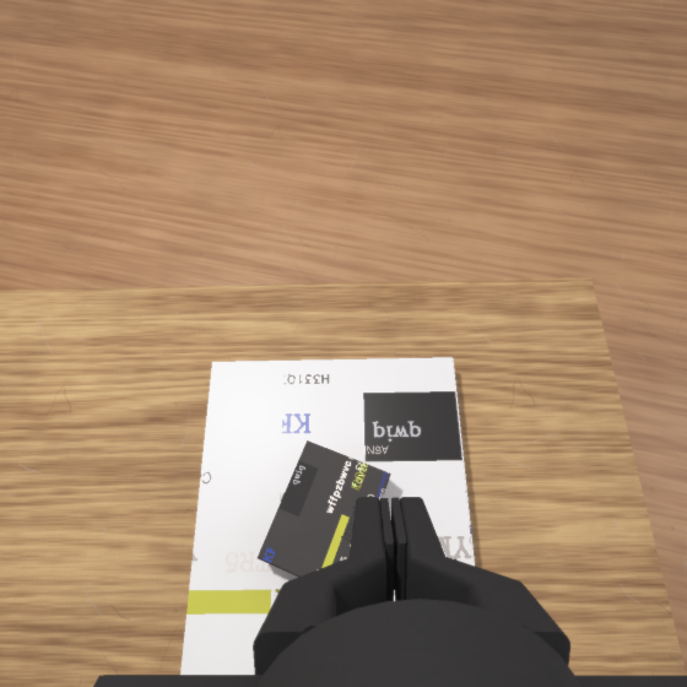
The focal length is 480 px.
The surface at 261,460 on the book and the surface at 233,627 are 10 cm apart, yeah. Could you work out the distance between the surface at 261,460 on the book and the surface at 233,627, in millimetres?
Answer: Between the surface at 261,460 on the book and the surface at 233,627, the distance is 100 millimeters.
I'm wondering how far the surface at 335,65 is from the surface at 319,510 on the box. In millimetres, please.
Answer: Between the surface at 319,510 on the box and the surface at 335,65, the distance is 459 millimeters.
